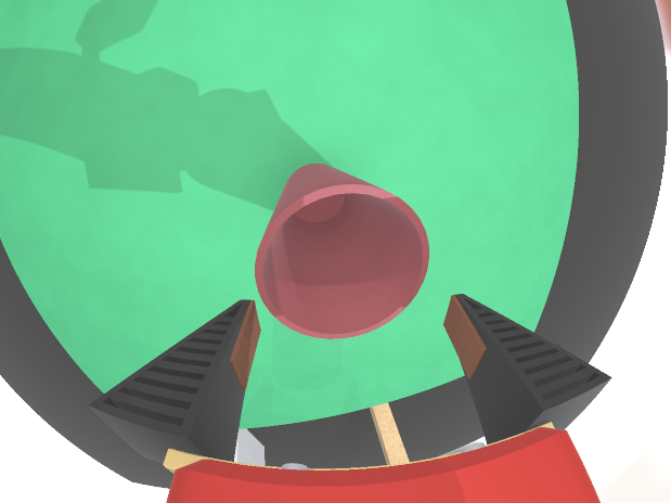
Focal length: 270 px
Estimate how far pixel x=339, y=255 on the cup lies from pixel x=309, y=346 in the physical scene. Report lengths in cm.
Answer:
approx. 14.1cm
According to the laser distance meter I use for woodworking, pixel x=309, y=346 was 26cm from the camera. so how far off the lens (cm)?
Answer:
26cm
